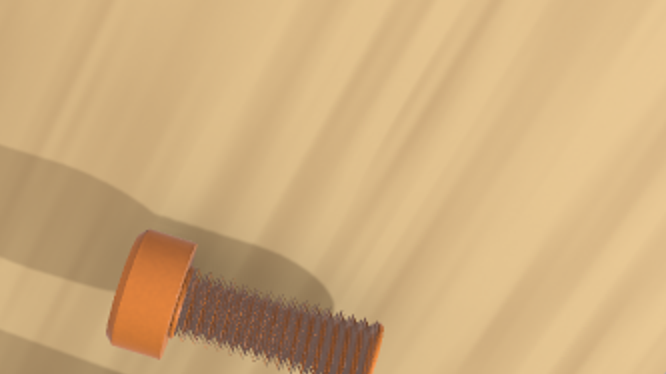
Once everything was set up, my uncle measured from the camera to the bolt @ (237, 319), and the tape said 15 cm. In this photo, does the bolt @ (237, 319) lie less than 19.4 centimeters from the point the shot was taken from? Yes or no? Yes
